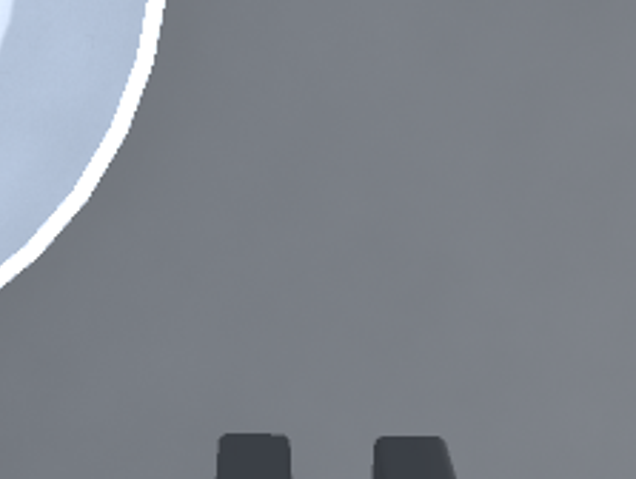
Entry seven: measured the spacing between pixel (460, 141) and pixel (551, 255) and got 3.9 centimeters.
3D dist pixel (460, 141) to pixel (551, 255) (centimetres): 3.9
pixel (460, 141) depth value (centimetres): 25.2
